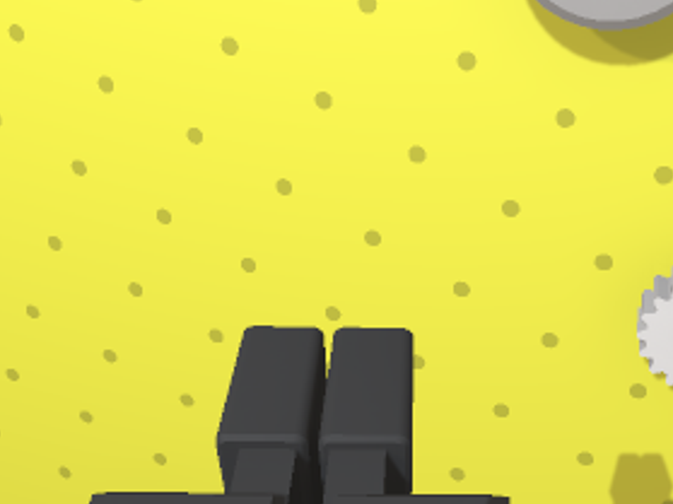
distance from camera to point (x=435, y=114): 0.389 m
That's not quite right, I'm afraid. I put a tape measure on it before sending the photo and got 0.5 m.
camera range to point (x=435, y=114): 0.5 m
